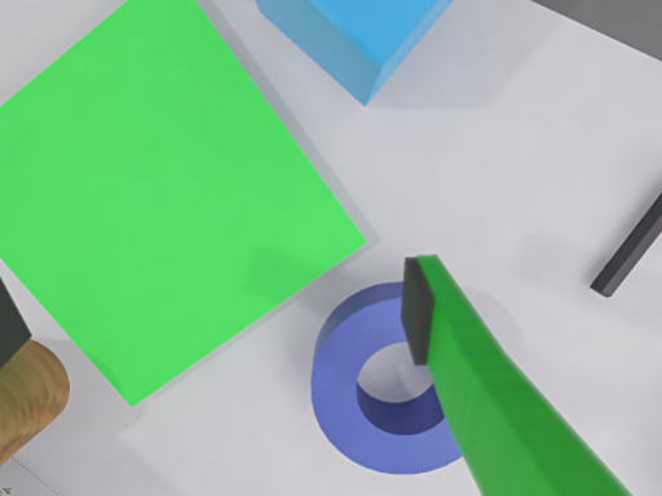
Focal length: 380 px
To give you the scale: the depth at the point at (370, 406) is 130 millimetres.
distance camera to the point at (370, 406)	130 millimetres
